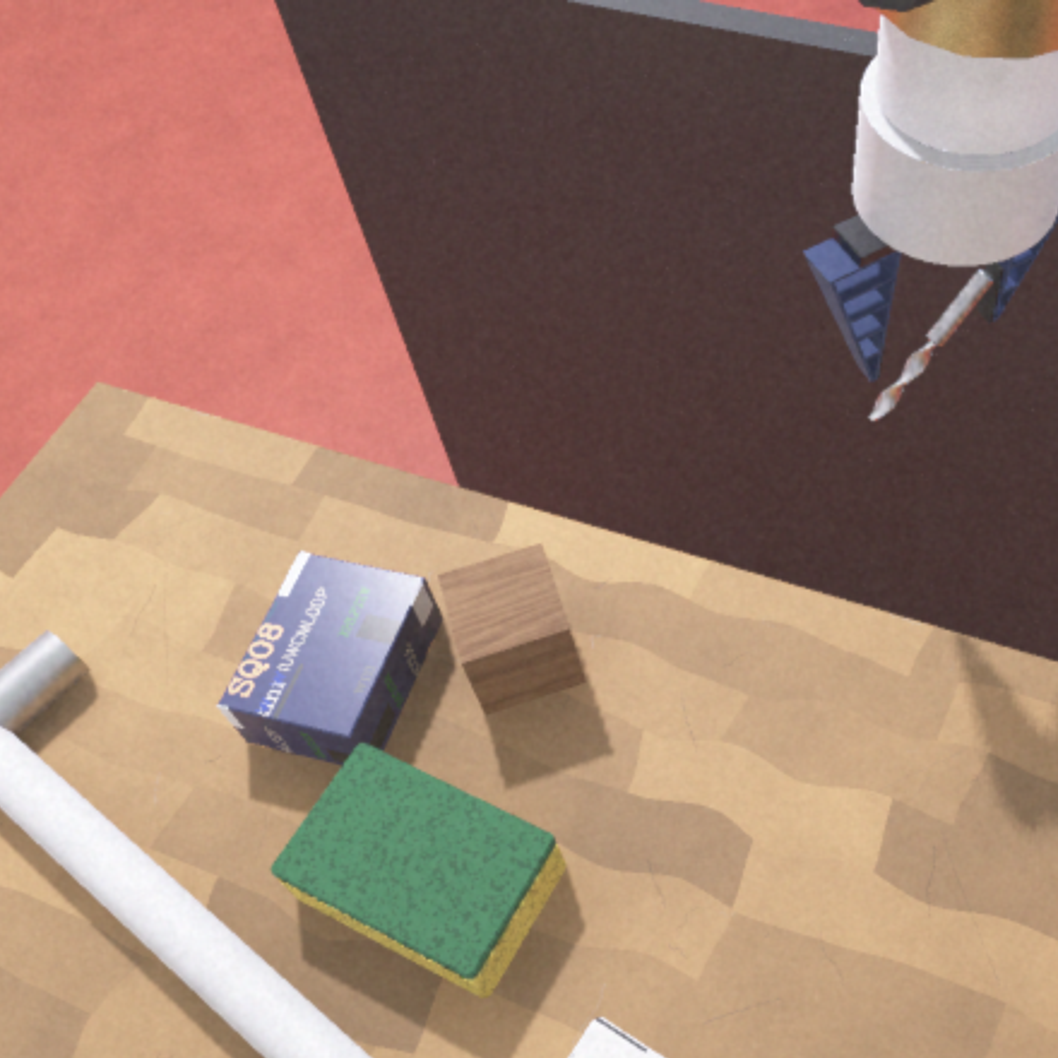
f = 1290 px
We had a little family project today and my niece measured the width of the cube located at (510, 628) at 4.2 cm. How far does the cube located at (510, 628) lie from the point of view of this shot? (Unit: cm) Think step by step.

Real size ≈ 4.2 cm (from the question)
Endpoints: (458, 646), (563, 612)
Size in pixels = √((563 − 458)² + (646 − 612)²) = 110 px
Distance from the camera = focal length × real size ÷ size in pixels = 1290 × 4.2 ÷ 110 = 49.3 cm
